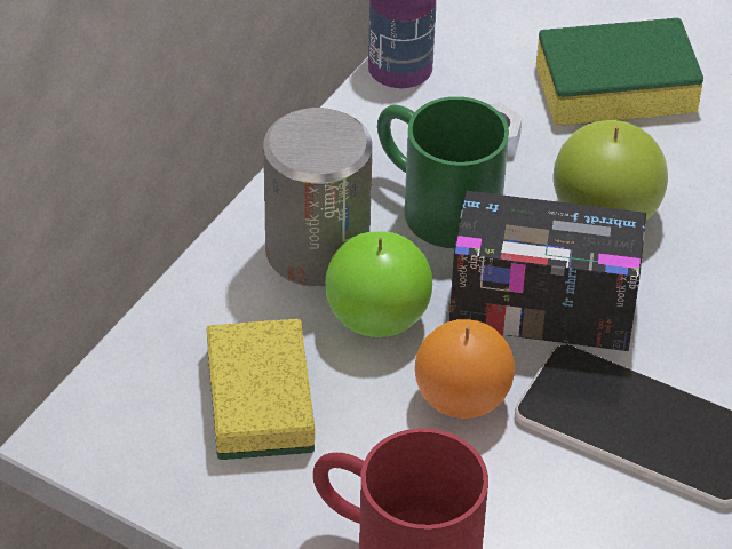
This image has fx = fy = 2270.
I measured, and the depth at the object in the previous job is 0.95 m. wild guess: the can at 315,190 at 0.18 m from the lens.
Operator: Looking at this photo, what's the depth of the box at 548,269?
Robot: The camera sees the box at 548,269 at a depth of 1.51 m.
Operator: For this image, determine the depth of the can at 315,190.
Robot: The distance between the lens and the can at 315,190 is 1.52 m.
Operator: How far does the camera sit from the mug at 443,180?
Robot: Seen from the camera, the mug at 443,180 lies at a depth of 1.58 m.
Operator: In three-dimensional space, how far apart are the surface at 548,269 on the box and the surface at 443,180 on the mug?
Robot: Taking depth into account, the surface at 548,269 on the box and the surface at 443,180 on the mug are 0.11 m apart.
